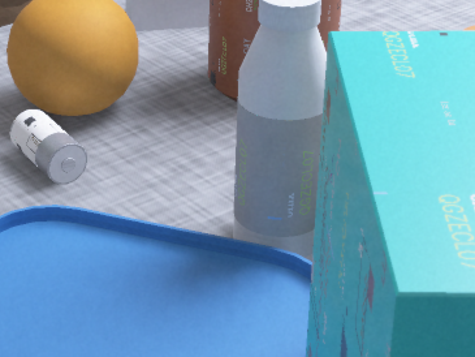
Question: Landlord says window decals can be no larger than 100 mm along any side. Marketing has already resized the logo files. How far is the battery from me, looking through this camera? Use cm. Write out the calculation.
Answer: Actual span ≈ 2.5 cm
Edge pixels: (32, 161), (63, 131)
Span in pixels = sqrt((63 - 32)^2 + (161 - 131)^2) = 43 px
Focal length ≈ 1360 px
Depth = focal length * actual span / span in pixels = 1360 * 2.5 / 43 = 79.1 cm
